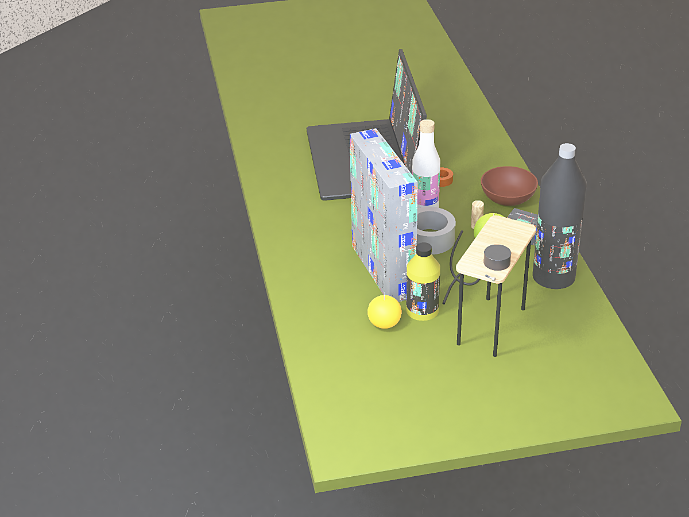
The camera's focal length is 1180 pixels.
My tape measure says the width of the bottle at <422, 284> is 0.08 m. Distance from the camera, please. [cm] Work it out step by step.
True span = 8.0 cm (from the question)
Endpoints: (406, 281), (439, 281)
Span in pixels = 439 - 406 = 33 px
Depth = focal length × true span / span in pixels = 1180 × 8.0 / 33 = 286.1 cm
